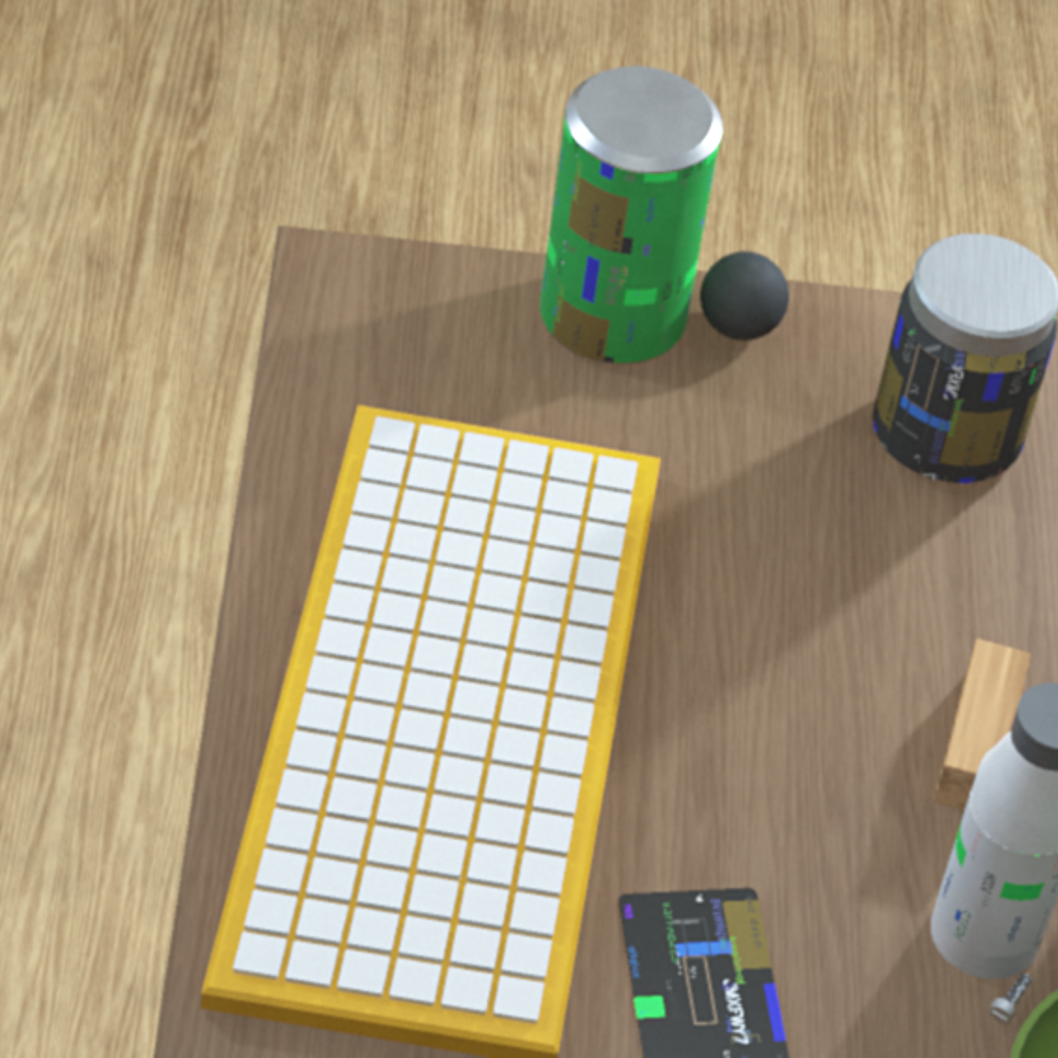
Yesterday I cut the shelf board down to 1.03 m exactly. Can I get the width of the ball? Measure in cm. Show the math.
Depth ≈ 143.8 cm
Edges: (700, 296), (788, 296)
Size in the image = 788 − 700 = 88 px
Focal length ≈ 3270 px
True size = depth × size in the image ÷ focal length = 143.8 × 88 ÷ 3270 = 3.9 cm
